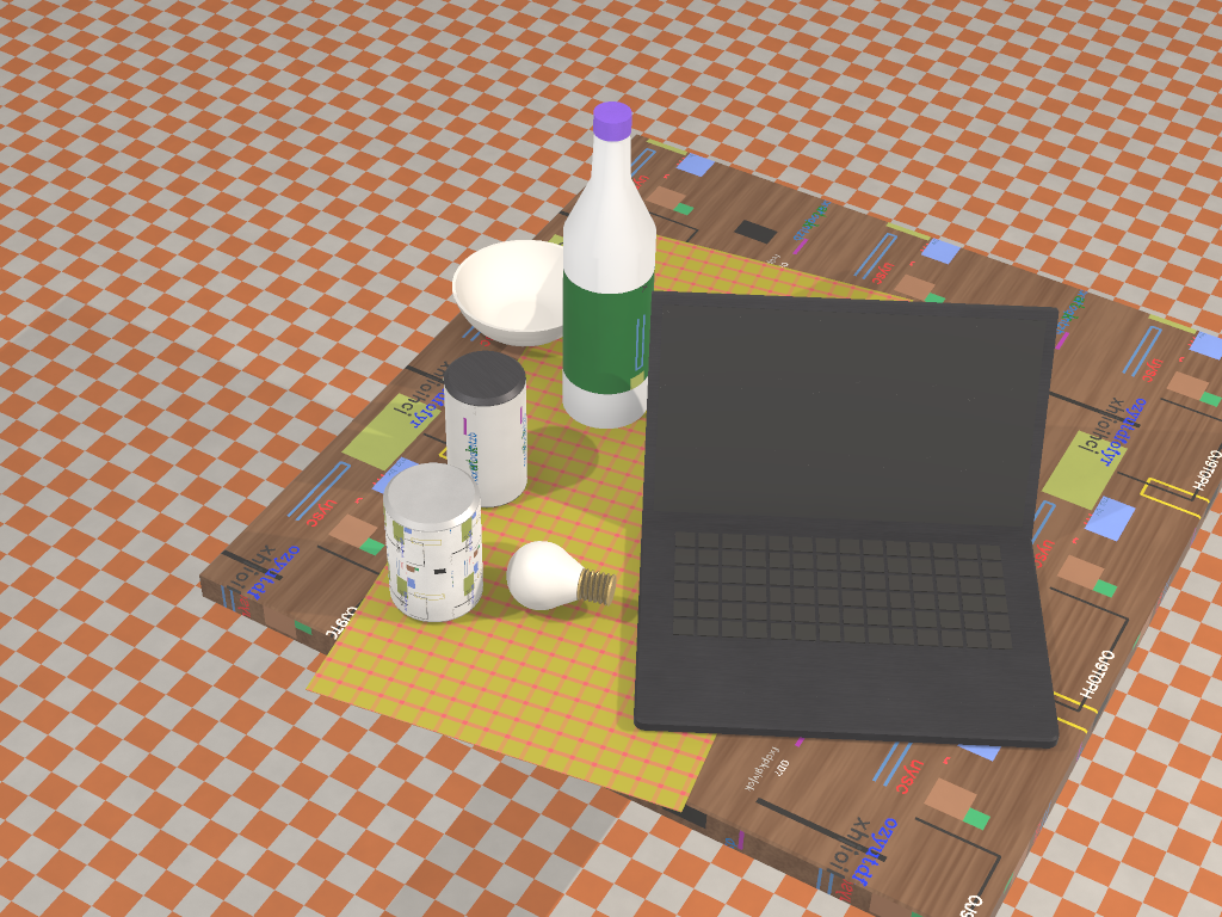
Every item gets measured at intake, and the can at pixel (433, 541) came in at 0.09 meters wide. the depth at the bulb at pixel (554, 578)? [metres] 2.06 meters
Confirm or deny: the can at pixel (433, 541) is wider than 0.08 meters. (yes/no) yes
